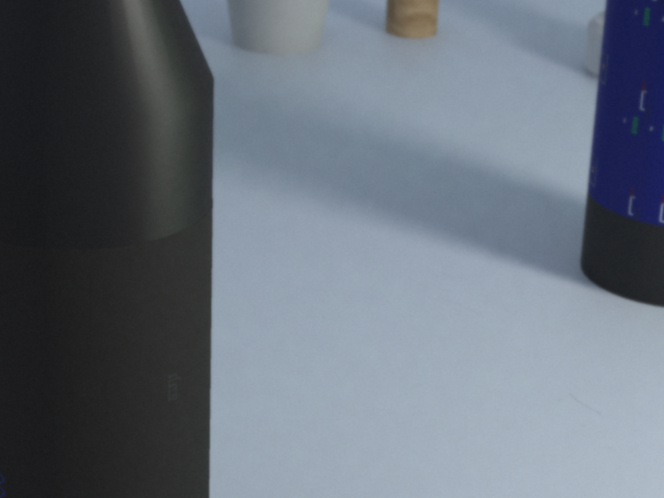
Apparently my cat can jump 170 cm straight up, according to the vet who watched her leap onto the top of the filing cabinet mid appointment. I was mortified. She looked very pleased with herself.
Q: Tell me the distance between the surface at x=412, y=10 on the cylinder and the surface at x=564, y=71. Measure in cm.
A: 12.2 cm
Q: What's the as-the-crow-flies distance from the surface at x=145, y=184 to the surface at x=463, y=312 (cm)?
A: 35.4 cm
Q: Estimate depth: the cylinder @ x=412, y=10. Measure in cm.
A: 120.7 cm
